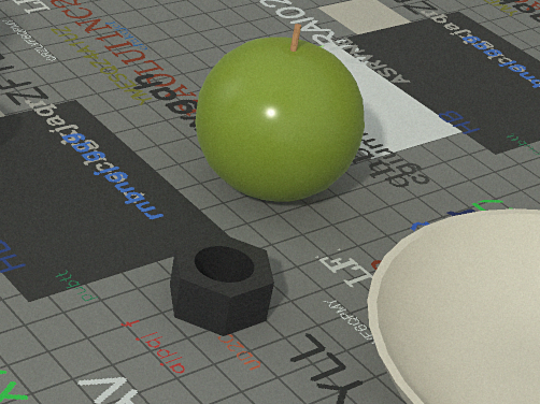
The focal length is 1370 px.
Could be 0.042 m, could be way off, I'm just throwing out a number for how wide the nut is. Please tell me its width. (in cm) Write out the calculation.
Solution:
Distance ≈ 46.4 cm
Opposite edges: (171, 274), (271, 294)
Size in the image = √((271 - 171)² + (294 - 274)²) = 102 px
True size = distance · size in the image / focal length = 46.4 · 102 / 1370 = 3.5 cm
